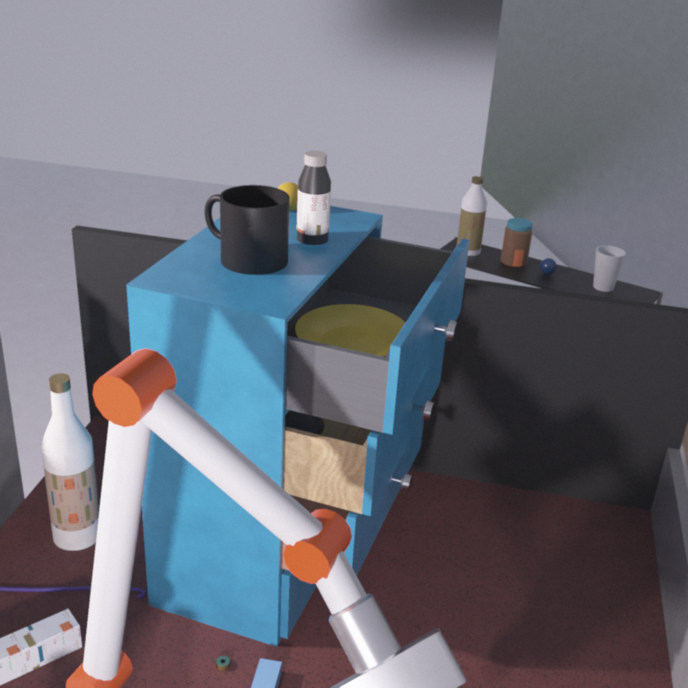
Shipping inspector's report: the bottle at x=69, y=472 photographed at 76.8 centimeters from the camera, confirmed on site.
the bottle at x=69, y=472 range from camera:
76.8 centimeters
